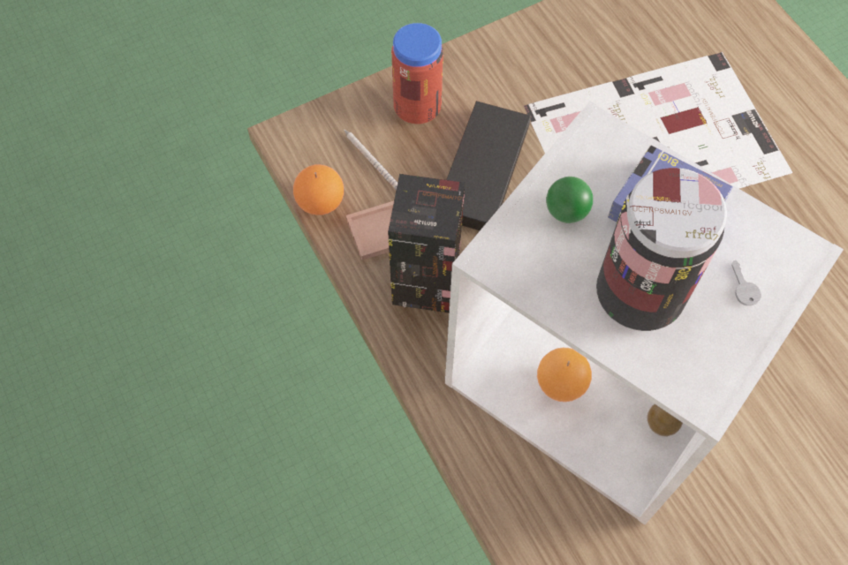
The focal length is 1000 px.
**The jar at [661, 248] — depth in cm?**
74.9 cm

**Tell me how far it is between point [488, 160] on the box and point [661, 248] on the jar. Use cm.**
56.2 cm

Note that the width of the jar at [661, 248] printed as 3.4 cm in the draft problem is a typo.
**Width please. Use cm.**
7.6 cm

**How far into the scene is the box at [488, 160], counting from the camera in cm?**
128.7 cm

